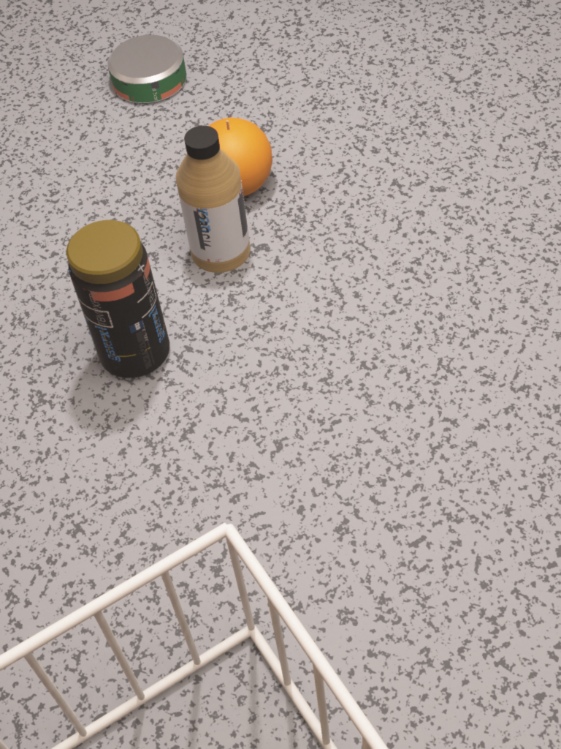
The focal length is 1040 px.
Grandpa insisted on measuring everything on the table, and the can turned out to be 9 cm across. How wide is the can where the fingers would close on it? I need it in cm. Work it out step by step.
Physical size = 9.0 cm (as stated)
No estimate is needed, so the answer is 9.0 cm.
